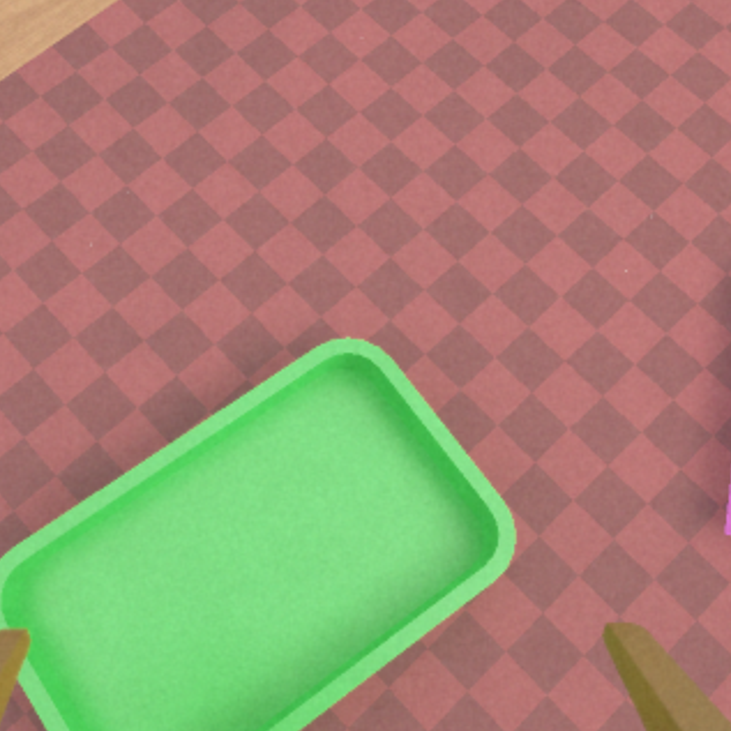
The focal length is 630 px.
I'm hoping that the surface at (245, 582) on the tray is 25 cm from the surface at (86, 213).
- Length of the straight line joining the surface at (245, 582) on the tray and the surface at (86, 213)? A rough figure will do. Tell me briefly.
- Around 17 cm.
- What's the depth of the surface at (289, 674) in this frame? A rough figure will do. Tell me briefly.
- Estimated at 22 cm.
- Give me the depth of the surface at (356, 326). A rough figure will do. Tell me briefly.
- Depth: 27 cm.
